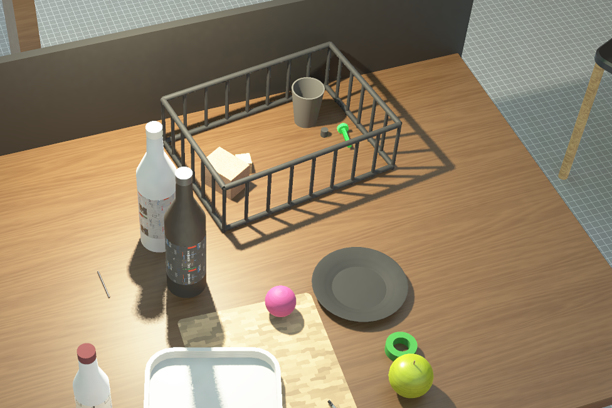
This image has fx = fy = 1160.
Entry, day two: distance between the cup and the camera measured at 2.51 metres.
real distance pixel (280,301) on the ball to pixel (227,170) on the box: 0.36 metres
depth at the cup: 2.51 metres
